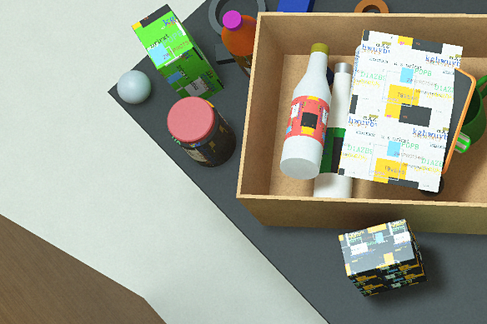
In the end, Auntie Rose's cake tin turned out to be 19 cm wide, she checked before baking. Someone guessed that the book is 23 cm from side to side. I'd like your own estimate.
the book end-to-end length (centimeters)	22
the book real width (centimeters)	15
